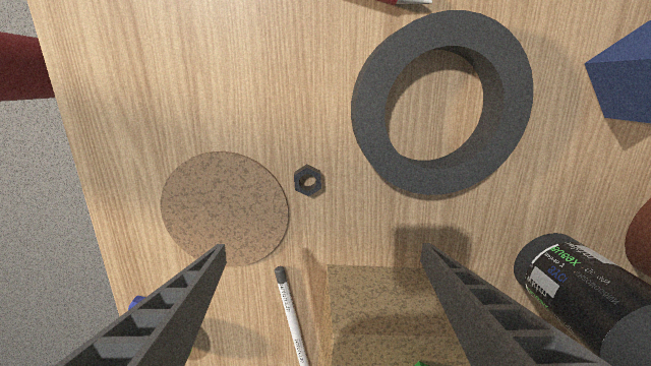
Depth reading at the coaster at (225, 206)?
0.222 m.
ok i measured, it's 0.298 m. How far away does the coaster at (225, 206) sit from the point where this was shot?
0.298 m.
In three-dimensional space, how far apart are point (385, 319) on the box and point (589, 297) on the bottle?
0.178 m.
